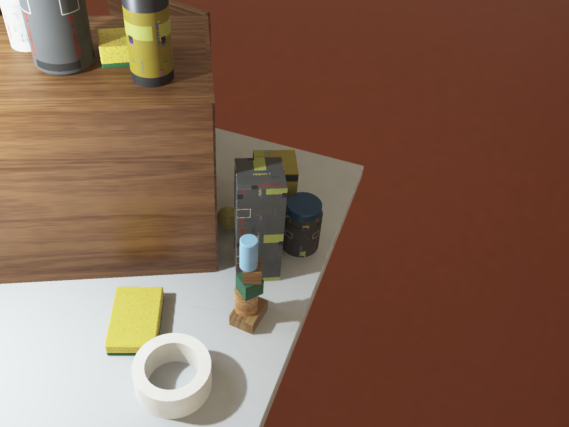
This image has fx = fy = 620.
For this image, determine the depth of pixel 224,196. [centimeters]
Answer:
119.9
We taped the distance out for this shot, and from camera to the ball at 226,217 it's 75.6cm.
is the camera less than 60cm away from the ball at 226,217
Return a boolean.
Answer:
False
